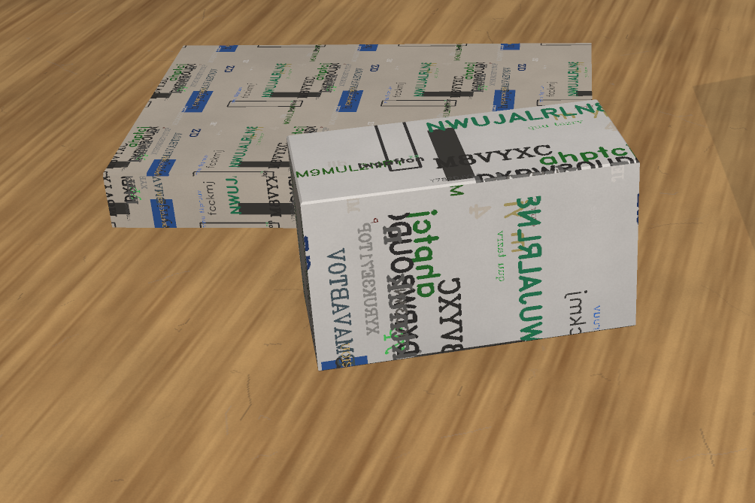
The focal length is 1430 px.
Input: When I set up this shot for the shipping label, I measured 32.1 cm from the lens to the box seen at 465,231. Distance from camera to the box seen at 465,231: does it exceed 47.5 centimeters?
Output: Nope
